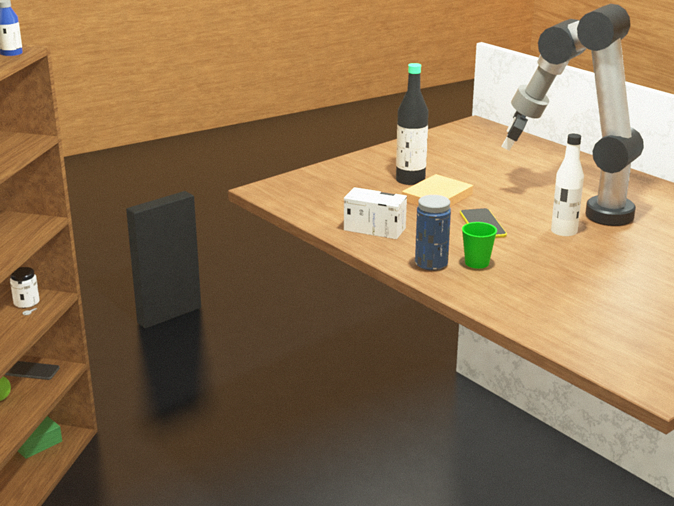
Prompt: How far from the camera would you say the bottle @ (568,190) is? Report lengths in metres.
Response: 2.31

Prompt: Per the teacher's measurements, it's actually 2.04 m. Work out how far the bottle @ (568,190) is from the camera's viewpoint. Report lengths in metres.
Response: 2.04

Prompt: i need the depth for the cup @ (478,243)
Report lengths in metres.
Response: 1.92

